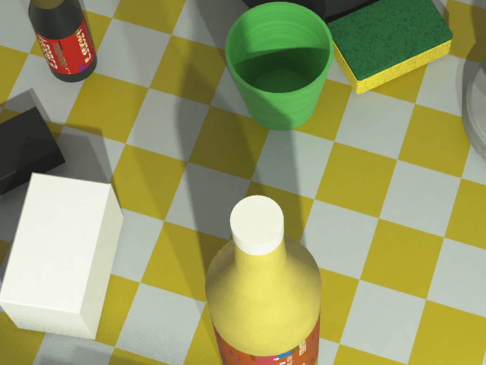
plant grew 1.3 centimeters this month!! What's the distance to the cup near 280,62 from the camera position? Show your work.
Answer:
Actual size ≈ 8.6 cm
Endpoints: (237, 84), (332, 41)
Size in the image = √((332 − 237)² + (84 − 41)²) = 104 px
Focal length ≈ 1160 px
Distance from the camera = focal length × actual size ÷ size in the image = 1160 × 8.6 ÷ 104 = 95.9 cm
